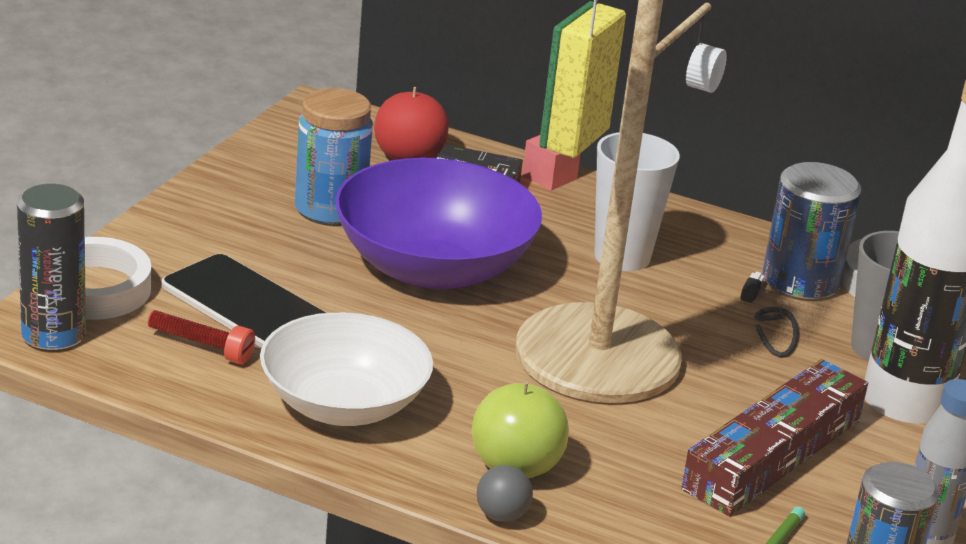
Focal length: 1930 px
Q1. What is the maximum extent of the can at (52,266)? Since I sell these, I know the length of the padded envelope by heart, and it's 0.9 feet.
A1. 0.5 feet

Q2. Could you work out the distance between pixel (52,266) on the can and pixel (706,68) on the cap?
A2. 1.9 feet

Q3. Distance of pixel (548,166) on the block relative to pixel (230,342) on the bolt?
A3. 1.5 feet

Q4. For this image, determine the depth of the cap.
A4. 5.4 feet

